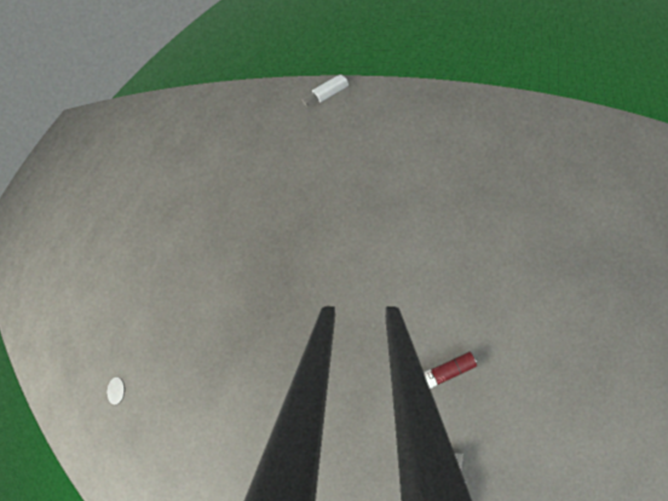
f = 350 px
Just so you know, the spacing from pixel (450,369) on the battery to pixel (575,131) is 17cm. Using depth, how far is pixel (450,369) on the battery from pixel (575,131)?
17cm

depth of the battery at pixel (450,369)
13.6cm

